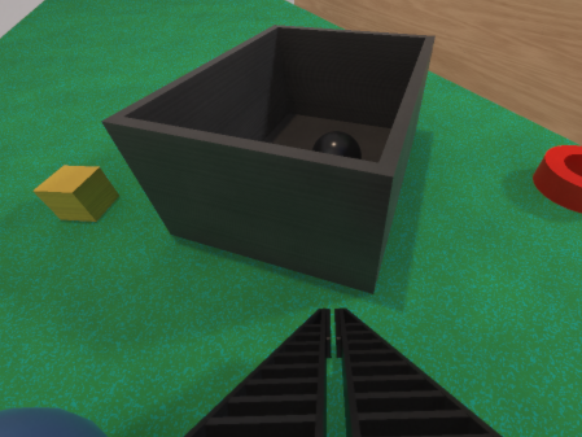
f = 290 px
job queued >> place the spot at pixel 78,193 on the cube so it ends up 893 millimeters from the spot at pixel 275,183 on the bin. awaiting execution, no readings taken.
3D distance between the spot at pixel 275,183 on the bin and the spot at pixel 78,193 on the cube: 151 millimeters
